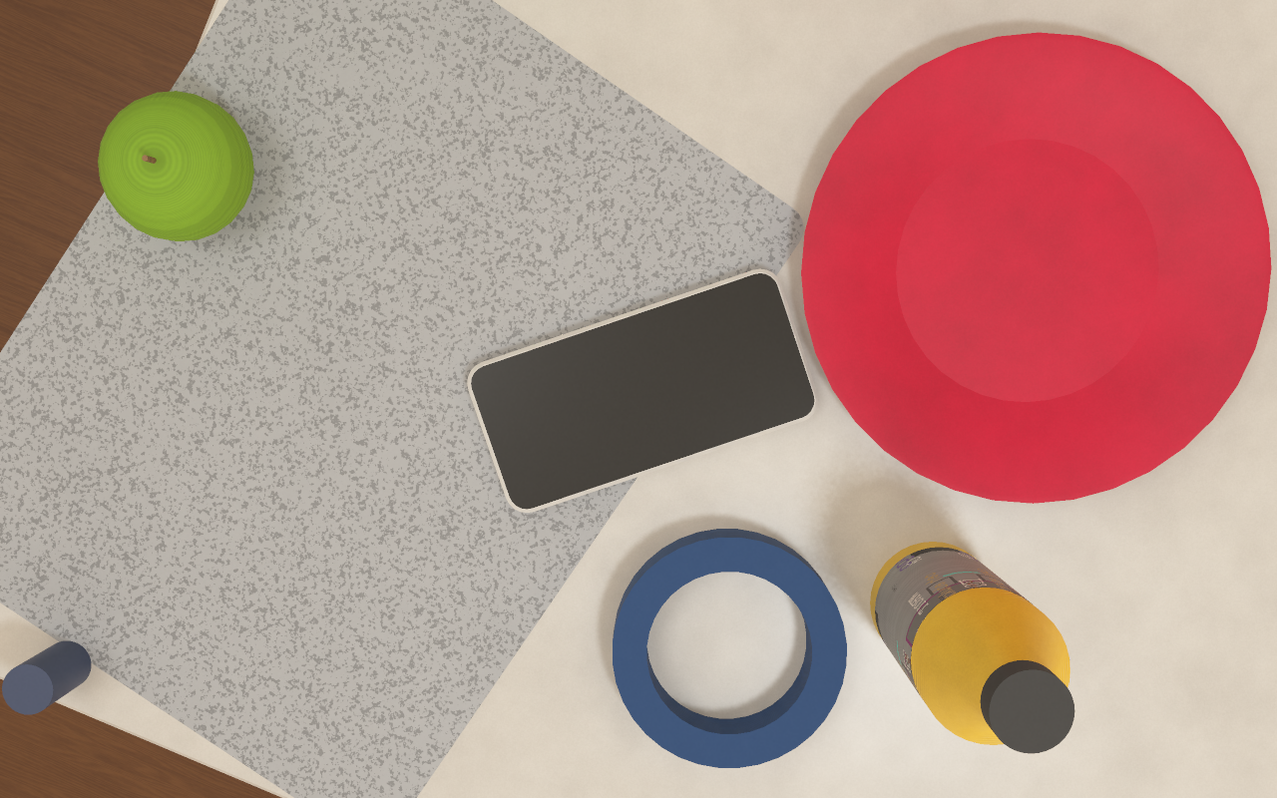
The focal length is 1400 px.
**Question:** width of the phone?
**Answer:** 73mm

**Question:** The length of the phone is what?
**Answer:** 152mm

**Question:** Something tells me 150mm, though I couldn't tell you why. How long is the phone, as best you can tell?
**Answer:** 152mm

